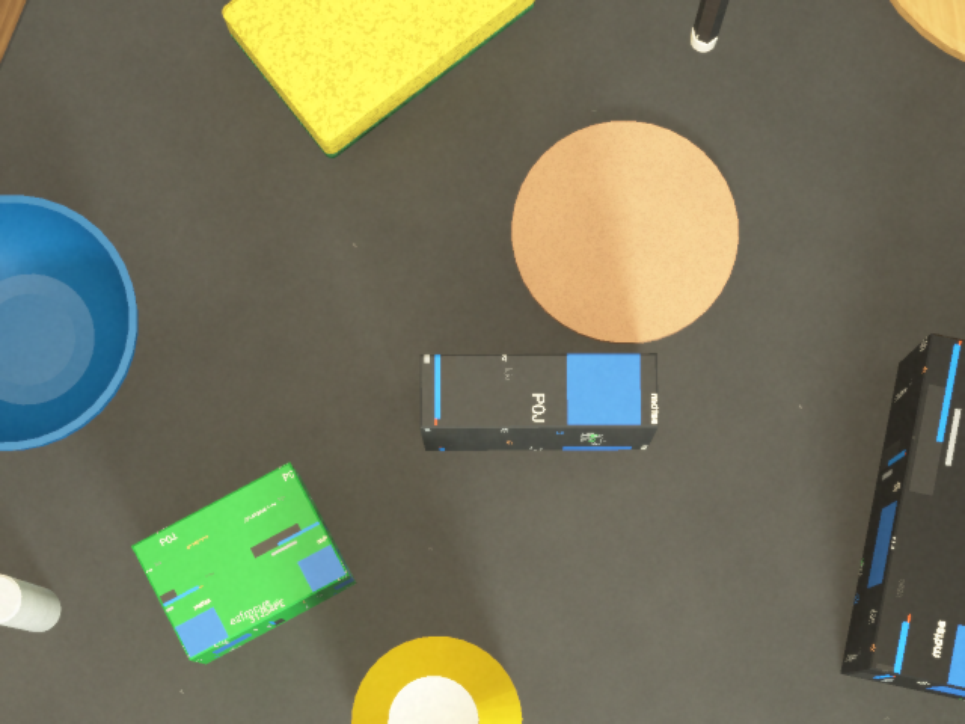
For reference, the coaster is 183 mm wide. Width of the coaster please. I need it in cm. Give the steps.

Physical size ≈ 18.3 cm (as stated)
So the width is 18.3 cm.
